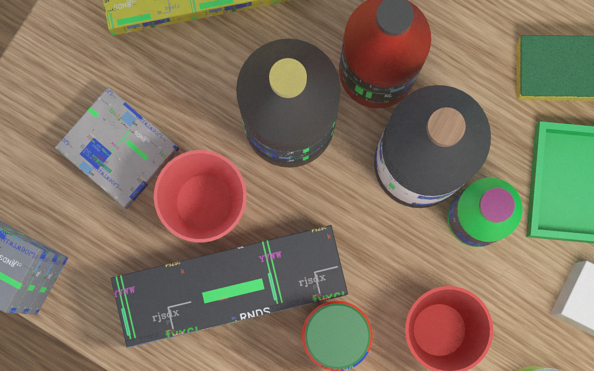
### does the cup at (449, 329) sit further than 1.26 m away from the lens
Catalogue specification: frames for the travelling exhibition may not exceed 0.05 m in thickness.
Yes

